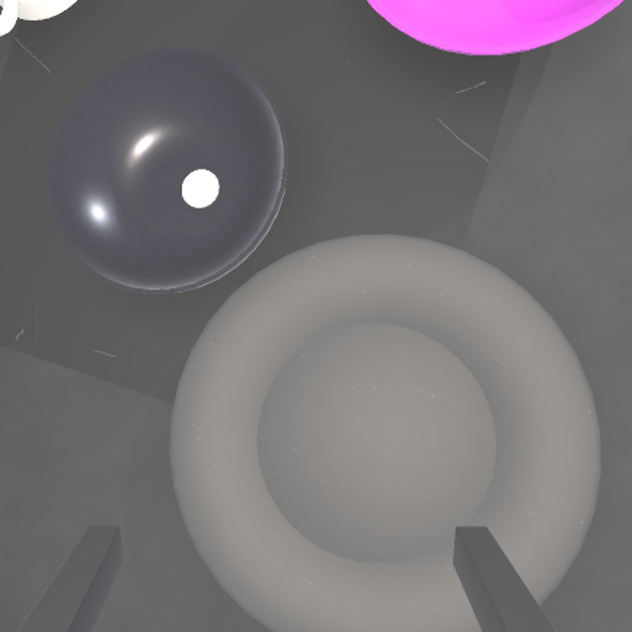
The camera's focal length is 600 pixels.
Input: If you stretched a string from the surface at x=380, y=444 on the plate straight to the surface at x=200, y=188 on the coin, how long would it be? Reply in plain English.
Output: Straight-line distance, the surface at x=380, y=444 on the plate to the surface at x=200, y=188 on the coin: 20.3 centimetres.
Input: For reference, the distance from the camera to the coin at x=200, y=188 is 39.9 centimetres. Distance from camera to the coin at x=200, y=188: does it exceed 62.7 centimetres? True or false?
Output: false
